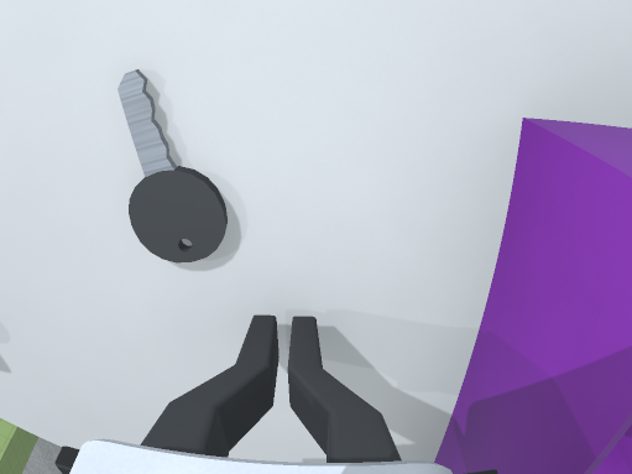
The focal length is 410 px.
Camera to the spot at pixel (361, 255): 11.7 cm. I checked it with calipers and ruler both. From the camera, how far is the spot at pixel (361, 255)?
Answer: 11.7 cm.
